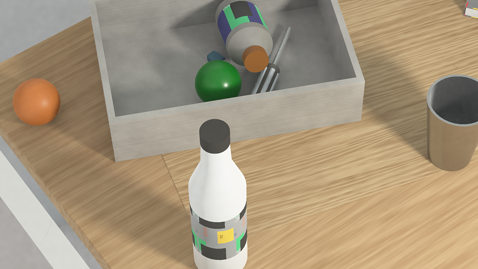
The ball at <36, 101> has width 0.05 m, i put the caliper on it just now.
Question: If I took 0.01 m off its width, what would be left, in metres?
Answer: 0.04 m.

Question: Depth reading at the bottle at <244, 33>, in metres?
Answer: Approximately 1.33 m.

